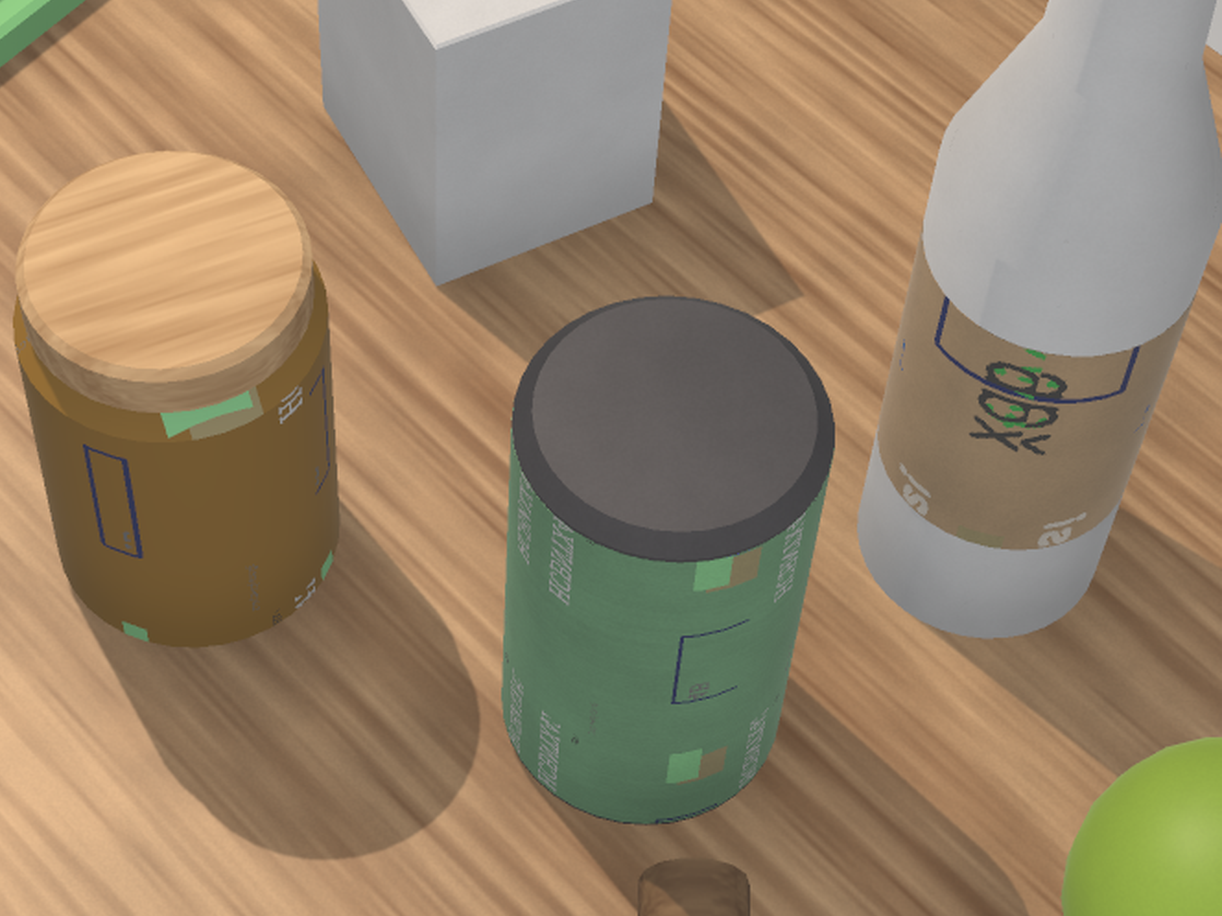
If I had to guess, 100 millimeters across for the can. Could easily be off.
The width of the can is 64 millimeters.
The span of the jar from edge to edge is 67 millimeters.
